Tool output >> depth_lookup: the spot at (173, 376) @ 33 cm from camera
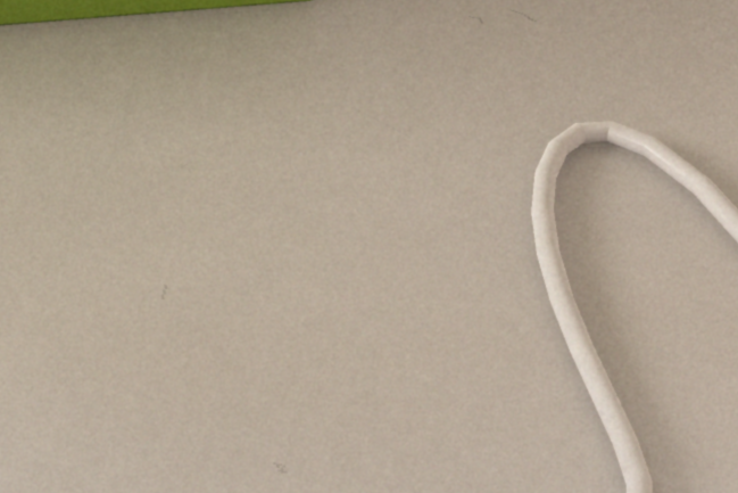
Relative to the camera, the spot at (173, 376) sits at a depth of 33 cm.
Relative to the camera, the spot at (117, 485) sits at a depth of 31 cm.
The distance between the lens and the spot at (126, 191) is 37 cm.
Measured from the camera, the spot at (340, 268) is 35 cm away.
